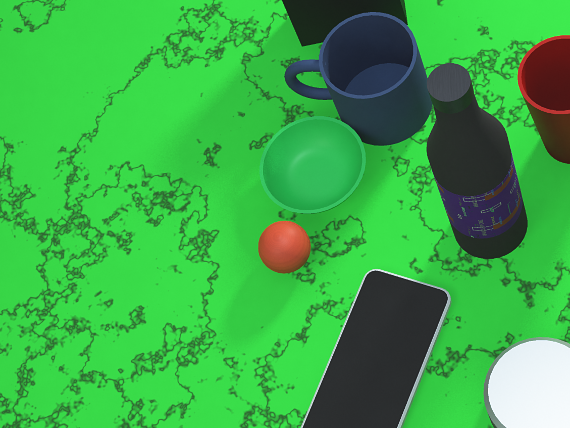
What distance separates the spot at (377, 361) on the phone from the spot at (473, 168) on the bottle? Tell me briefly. 19.3 cm
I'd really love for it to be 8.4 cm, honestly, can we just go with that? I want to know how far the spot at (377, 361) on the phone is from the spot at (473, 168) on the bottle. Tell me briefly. Just about 19.3 cm.
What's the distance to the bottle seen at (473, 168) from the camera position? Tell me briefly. It's about 115.6 cm away.
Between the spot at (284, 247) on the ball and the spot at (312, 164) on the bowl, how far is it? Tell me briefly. Roughly 9.9 cm in a straight line.
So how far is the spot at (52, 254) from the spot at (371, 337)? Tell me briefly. 29.6 cm
